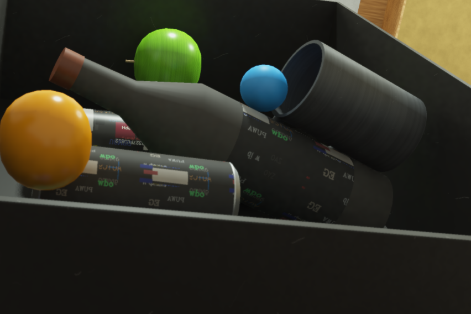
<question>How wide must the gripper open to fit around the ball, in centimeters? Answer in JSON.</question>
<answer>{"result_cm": 3.9}</answer>
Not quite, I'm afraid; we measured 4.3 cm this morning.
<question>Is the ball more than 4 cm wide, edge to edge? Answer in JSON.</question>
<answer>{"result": true}</answer>
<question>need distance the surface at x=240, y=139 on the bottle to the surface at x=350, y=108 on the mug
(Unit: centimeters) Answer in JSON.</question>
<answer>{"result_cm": 10.3}</answer>
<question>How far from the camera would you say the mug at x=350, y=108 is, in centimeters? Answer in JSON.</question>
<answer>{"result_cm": 68.1}</answer>
